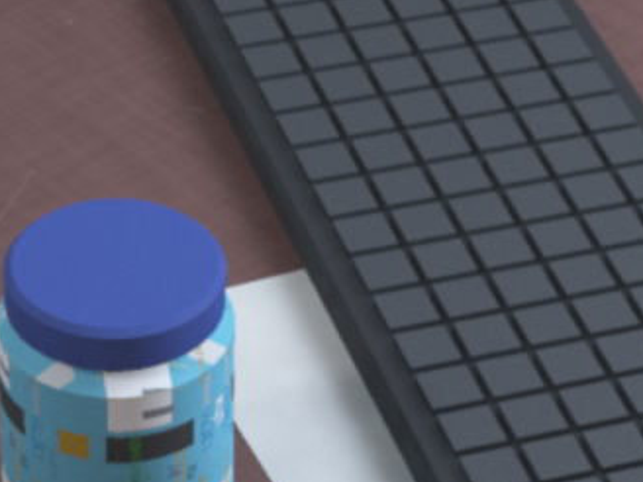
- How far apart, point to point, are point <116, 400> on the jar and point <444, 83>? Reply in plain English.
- Straight line: 260 mm.
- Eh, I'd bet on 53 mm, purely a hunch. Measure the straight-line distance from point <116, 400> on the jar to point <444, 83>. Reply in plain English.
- About 260 mm apart.
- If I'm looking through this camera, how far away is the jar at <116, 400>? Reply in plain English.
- 911 mm from the camera.
